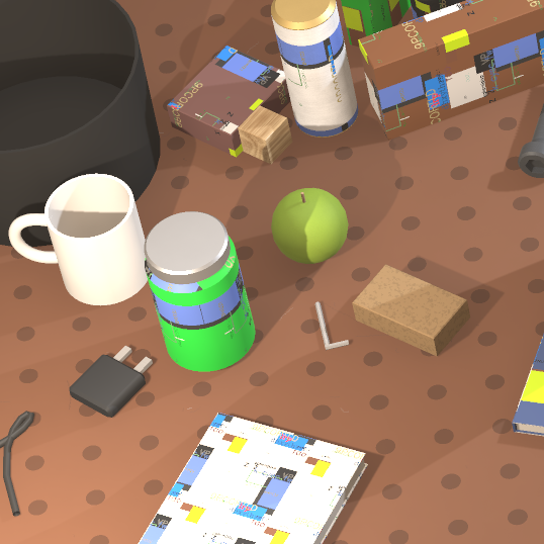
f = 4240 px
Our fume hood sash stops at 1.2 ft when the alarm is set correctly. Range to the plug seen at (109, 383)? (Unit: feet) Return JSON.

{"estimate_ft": 10.9}

